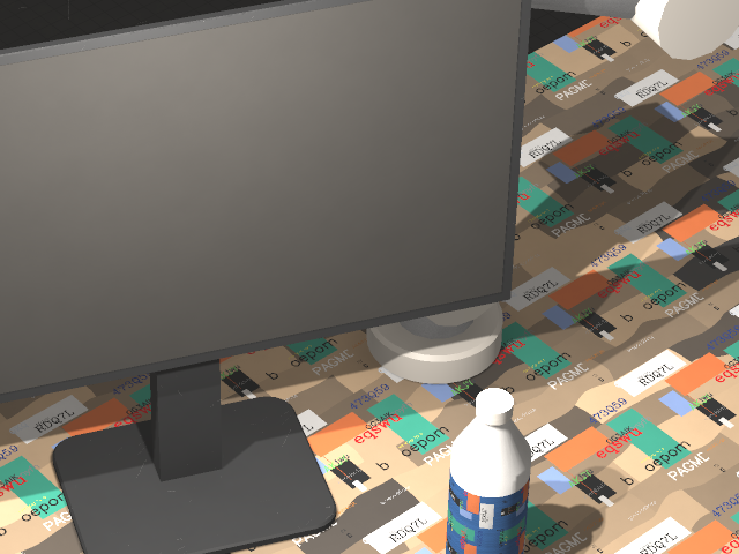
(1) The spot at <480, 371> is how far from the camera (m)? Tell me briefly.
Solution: About 2.63 m.
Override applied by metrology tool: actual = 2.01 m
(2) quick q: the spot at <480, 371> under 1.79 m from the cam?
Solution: no
